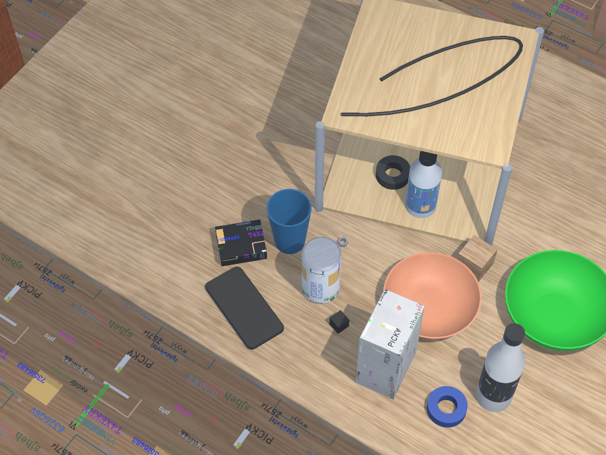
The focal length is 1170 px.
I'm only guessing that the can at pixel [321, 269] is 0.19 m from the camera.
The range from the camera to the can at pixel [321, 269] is 1.93 m.
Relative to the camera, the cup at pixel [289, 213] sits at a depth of 2.07 m.
